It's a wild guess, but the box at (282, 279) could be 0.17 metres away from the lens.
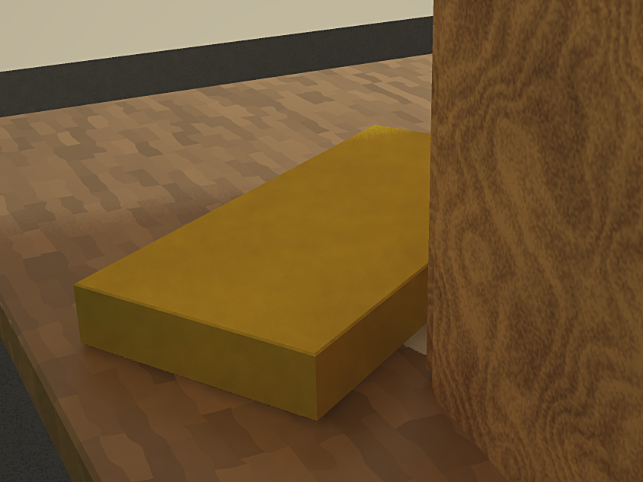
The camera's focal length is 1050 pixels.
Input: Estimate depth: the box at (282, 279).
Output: It's roughly 0.431 metres from the lens.
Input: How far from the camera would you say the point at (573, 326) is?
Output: It's 0.295 metres away.
